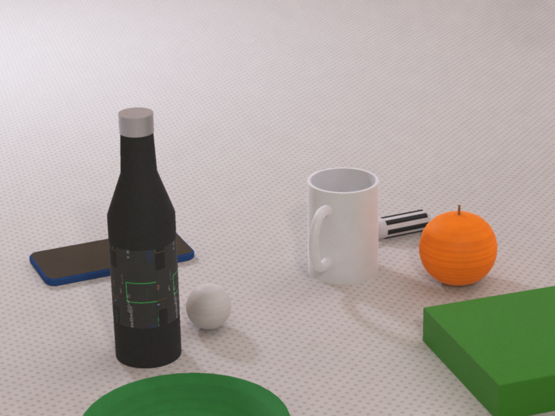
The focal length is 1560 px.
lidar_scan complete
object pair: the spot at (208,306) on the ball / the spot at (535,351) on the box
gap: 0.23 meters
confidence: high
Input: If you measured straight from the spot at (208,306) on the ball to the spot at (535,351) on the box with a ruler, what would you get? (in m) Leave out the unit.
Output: 0.23
